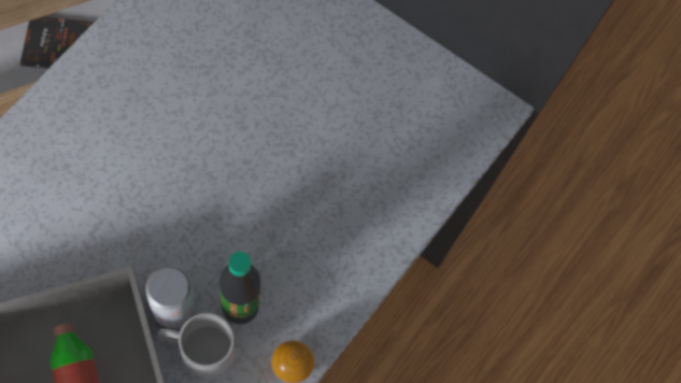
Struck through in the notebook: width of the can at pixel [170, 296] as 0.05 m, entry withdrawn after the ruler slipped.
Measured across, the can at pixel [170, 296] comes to 0.06 m.
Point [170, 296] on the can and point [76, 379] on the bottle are 0.18 m apart.
